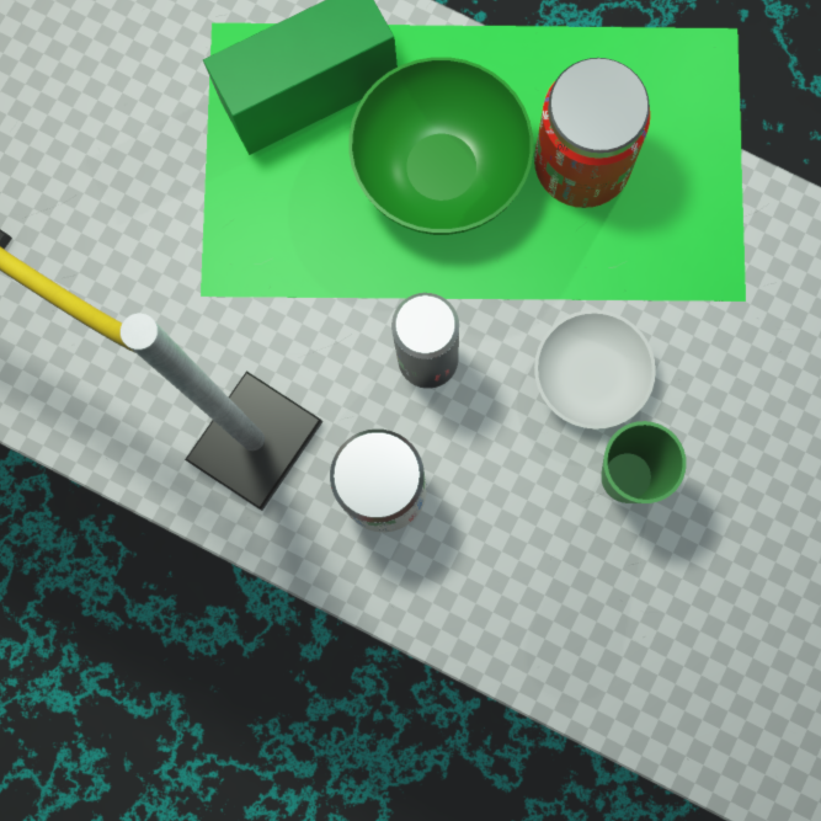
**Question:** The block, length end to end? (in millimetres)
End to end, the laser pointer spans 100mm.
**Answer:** roughly 155mm

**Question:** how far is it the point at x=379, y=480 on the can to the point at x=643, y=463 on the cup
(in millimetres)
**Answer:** roughly 248mm

